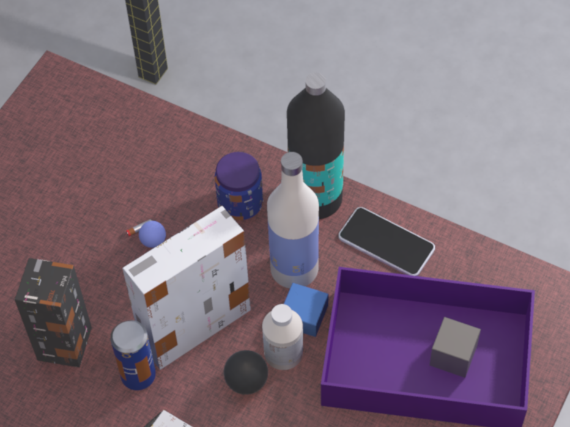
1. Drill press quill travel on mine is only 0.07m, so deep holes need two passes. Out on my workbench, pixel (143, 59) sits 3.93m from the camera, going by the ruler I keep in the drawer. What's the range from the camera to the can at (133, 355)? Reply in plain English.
2.23m from the camera.
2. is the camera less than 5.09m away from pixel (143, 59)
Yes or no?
Yes
